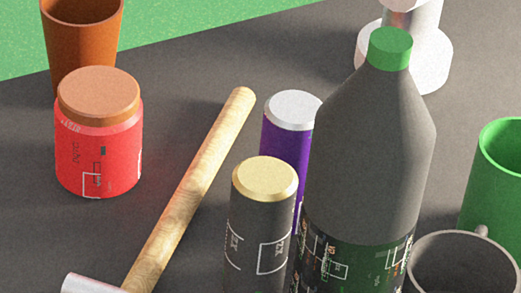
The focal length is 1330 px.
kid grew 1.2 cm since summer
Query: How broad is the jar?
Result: 7.8 cm
